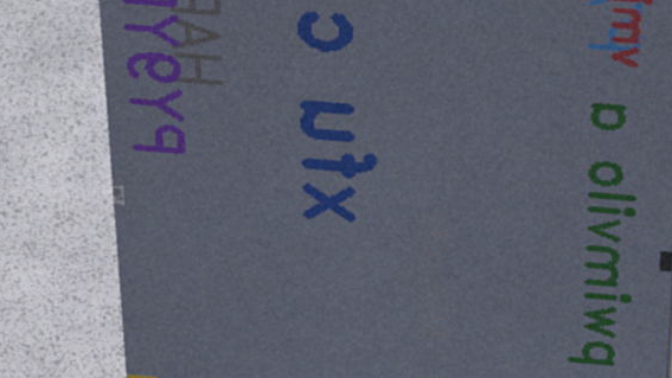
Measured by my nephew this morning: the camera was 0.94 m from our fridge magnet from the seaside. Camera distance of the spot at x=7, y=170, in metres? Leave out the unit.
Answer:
1.909
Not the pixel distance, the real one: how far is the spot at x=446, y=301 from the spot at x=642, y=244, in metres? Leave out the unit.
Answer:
0.023
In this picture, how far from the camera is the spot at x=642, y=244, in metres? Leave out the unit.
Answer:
0.368
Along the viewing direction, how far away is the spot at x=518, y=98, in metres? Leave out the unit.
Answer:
0.358
